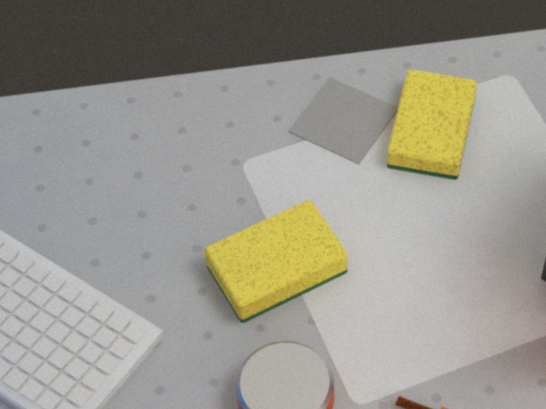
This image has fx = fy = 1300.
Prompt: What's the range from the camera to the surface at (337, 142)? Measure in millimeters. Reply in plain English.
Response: Its depth is about 1303 millimeters.

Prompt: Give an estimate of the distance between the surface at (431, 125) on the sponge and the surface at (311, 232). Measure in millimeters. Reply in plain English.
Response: roughly 176 millimeters

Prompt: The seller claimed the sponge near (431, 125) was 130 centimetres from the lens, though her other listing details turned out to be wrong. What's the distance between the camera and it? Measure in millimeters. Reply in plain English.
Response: Somewhere near 1280 millimeters.

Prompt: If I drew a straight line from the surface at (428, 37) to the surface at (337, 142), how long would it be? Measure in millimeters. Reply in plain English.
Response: It's about 942 millimeters.

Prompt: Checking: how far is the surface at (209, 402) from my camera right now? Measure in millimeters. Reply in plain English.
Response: Looks like 1147 millimeters.

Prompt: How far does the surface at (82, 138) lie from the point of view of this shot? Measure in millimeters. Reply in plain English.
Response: About 1324 millimeters.

